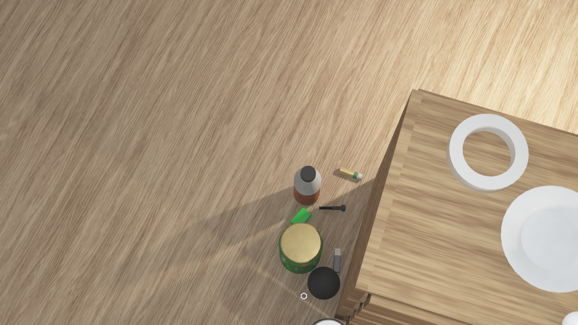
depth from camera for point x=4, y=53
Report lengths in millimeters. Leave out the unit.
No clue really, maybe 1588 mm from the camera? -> 1731
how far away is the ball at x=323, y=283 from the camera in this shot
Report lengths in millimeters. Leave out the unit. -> 1523
